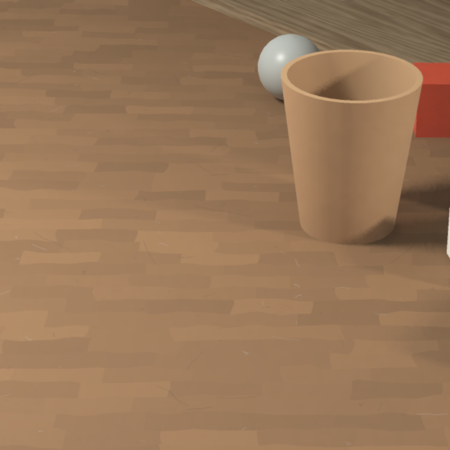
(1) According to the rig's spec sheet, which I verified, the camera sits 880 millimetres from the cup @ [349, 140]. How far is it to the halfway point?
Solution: 440 millimetres
